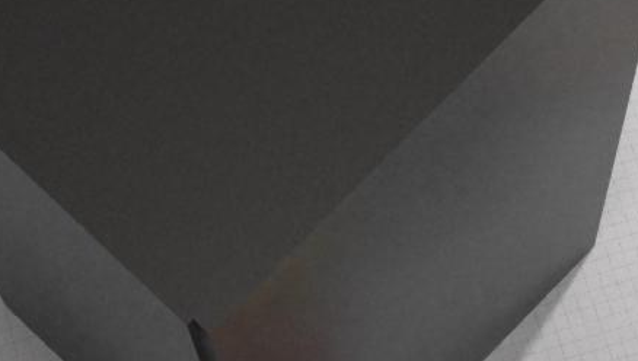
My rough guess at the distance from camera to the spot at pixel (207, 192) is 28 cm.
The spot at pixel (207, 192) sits 99 cm from the camera.
